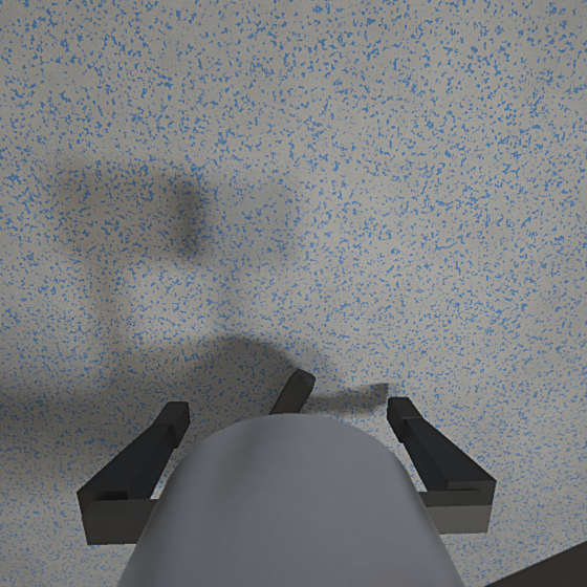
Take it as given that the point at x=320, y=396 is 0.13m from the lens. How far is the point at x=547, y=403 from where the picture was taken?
About 0.133m.
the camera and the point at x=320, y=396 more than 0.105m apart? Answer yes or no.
Yes.
